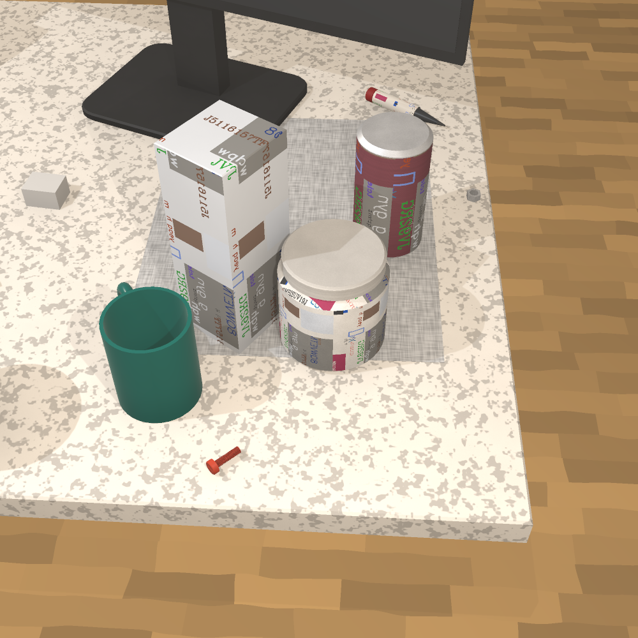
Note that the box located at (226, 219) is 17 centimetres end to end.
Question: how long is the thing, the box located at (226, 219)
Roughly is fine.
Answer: That's given as 17 centimetres.

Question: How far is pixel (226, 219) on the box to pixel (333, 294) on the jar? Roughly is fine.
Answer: I get 8 centimetres.

